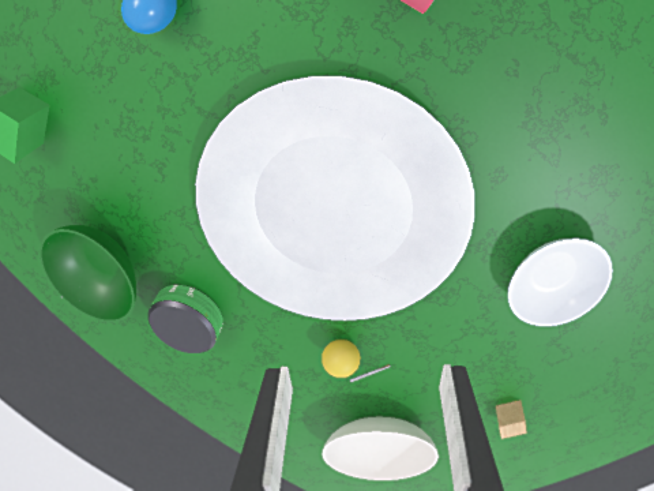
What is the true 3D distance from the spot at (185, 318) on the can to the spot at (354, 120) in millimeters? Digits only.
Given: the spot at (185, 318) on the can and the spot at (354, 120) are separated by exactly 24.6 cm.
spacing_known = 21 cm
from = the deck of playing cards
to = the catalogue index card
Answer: 246
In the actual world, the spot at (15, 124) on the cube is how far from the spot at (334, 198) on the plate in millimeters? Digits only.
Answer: 277
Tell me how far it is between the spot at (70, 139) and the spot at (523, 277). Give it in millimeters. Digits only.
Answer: 426
